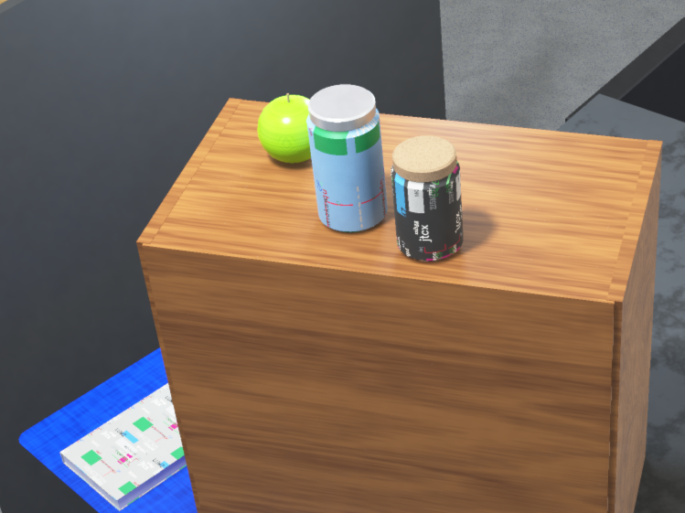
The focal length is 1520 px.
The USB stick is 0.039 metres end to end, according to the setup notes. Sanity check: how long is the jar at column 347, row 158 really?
0.15 metres
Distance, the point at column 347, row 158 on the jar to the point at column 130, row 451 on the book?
0.69 metres
